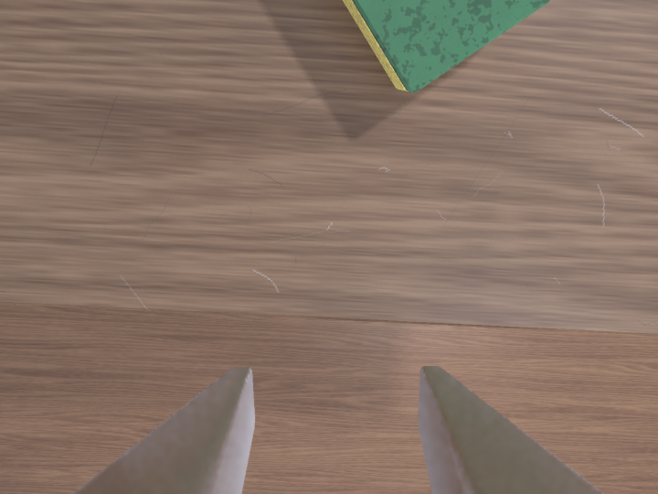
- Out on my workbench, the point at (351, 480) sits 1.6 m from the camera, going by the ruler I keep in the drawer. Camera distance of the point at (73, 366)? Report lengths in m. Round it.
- 1.47 m.
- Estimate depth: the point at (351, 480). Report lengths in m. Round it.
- The depth is 1.6 m.
